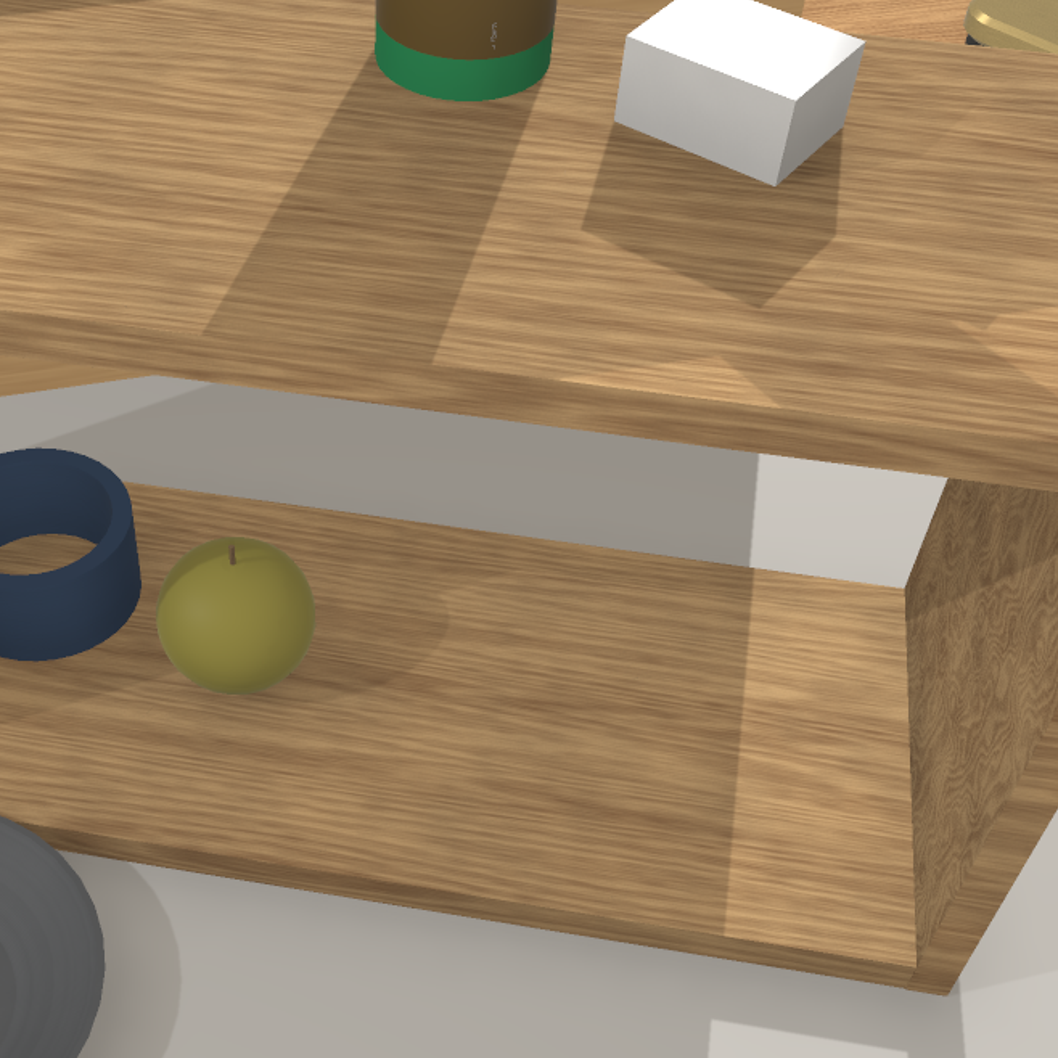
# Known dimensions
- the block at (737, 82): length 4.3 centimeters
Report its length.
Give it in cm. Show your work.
Actual span ≈ 4.3 cm (your figure)
No estimate is needed, so the answer is 4.3 cm.
